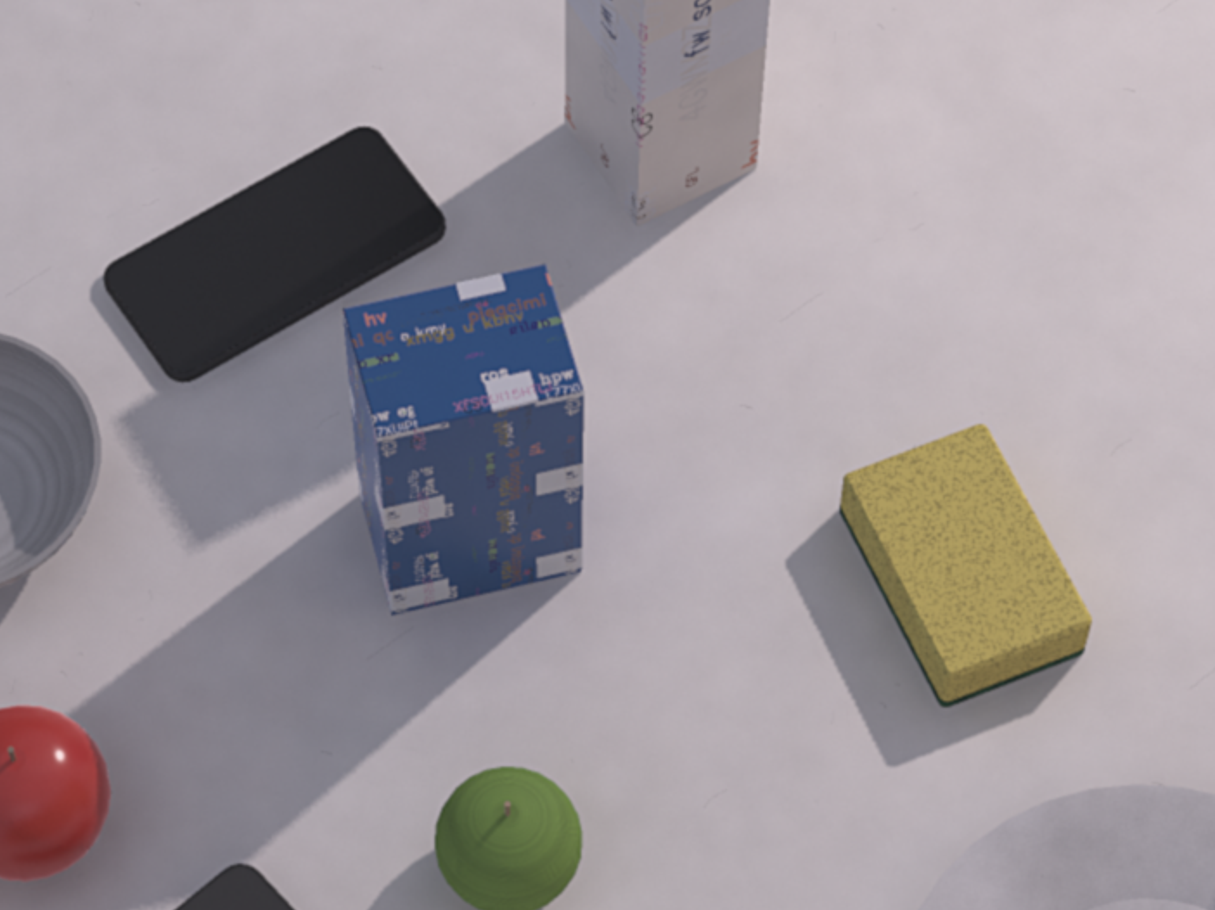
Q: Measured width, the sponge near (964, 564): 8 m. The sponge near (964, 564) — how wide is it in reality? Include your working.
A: 8 m can't be right, so I'll go by the picture.
Distance from the camera ≈ 176.9 cm
Opposite edges: (888, 603), (1040, 524)
Apparent size = √((1040 - 888)² + (603 - 524)²) = 171 px
Focal length ≈ 3990 px
Actual size = distance from the camera × apparent size / focal length = 176.9 × 171 / 3990 = 7.6 cm
